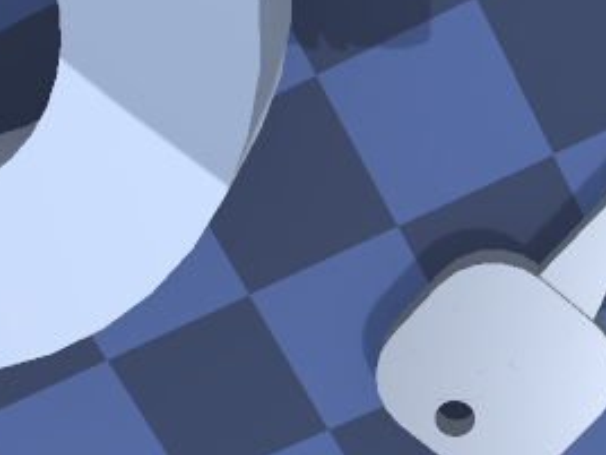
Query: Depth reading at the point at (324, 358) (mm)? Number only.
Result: 157
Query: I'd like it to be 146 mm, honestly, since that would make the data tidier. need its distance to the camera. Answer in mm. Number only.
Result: 157
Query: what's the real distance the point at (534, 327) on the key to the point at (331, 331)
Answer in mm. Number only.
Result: 20
